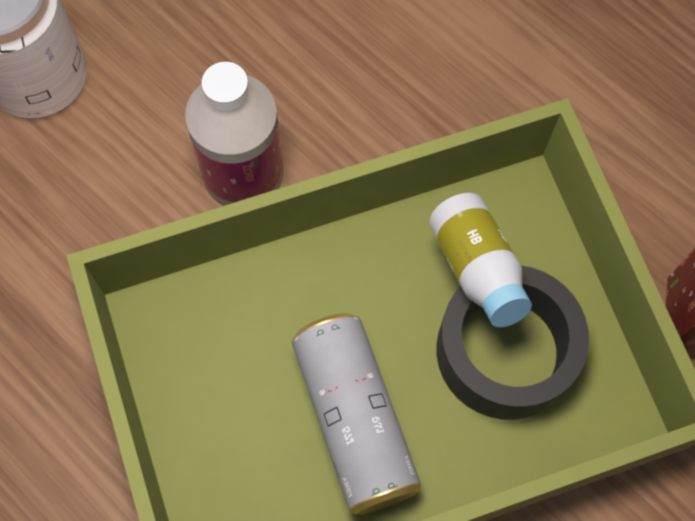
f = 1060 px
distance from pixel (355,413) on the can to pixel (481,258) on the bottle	0.136 meters.
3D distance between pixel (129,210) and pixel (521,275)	0.313 meters.
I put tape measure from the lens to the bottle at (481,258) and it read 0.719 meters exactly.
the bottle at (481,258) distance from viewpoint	0.719 meters.
